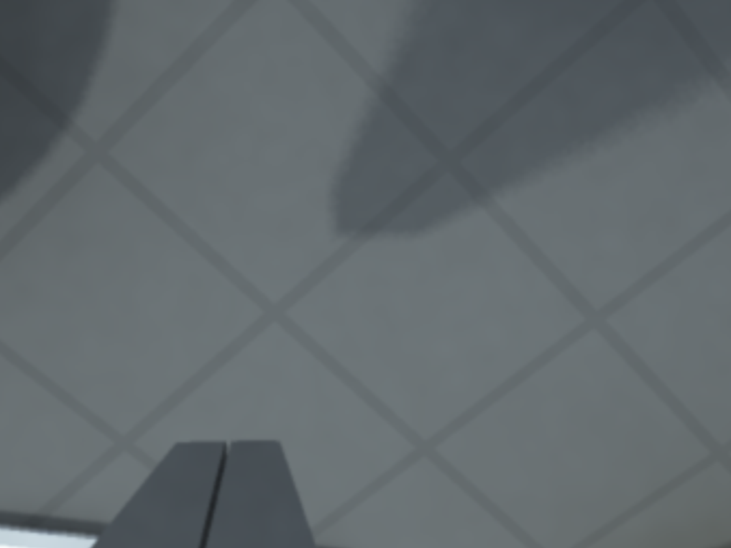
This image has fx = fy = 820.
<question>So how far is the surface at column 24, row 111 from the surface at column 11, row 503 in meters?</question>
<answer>0.088</answer>
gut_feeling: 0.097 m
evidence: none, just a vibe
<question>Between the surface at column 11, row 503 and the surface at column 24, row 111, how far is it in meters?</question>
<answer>0.088</answer>
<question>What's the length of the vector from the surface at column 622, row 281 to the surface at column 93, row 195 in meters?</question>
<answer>0.101</answer>
